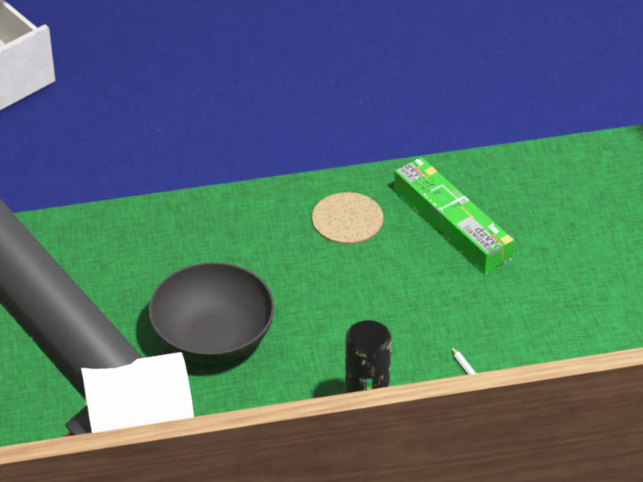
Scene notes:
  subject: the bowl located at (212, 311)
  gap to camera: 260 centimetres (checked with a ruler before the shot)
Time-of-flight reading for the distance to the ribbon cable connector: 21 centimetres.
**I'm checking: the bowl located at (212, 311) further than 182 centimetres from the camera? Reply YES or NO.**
YES

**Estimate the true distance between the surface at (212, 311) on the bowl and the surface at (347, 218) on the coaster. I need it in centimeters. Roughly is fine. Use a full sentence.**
The 3D distance between the surface at (212, 311) on the bowl and the surface at (347, 218) on the coaster comes to 24 centimetres.

